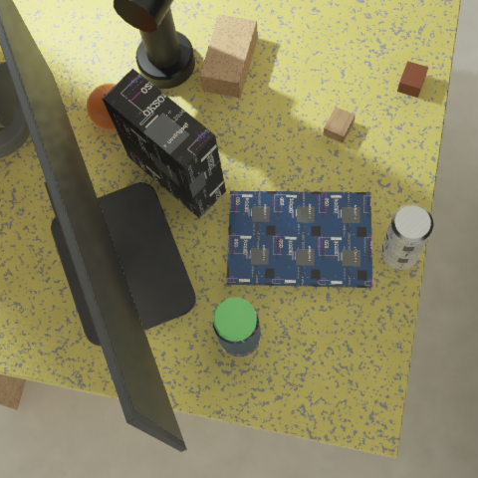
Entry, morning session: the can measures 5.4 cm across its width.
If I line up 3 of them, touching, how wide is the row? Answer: 16.2 cm
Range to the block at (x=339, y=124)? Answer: 131 cm
